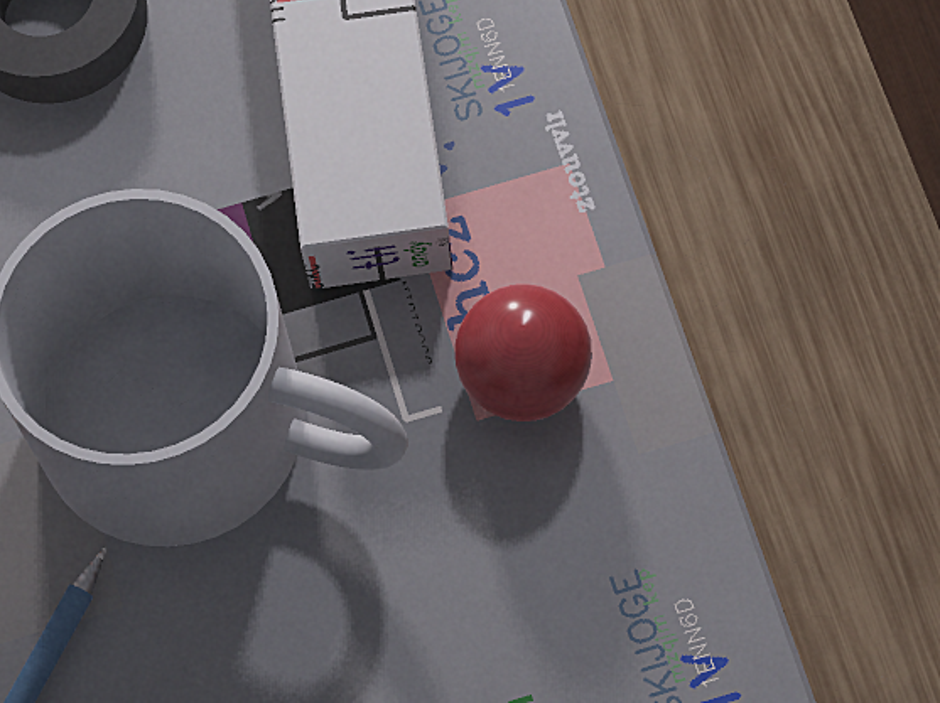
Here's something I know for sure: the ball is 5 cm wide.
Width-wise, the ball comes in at 5 cm.
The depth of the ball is 98 cm.
